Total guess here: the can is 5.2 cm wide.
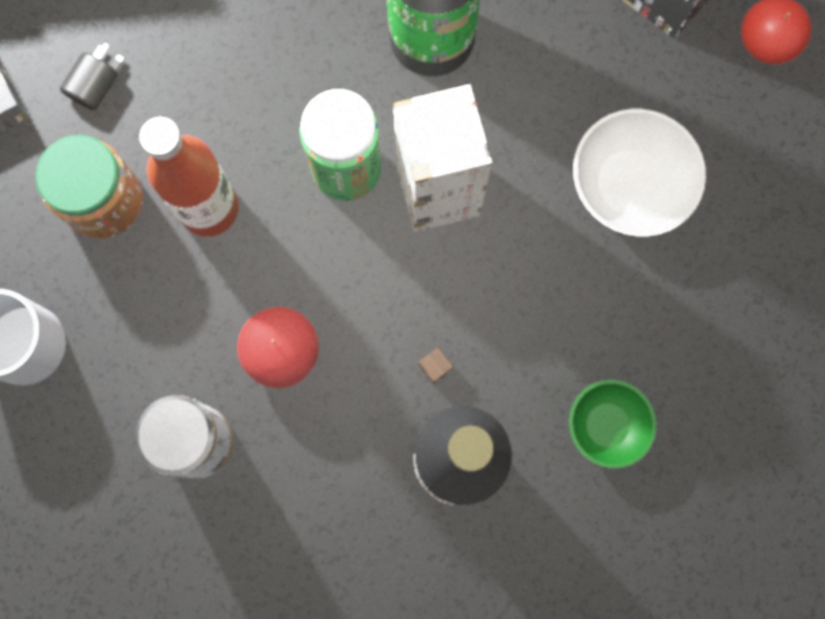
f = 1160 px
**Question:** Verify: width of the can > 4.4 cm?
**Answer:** yes

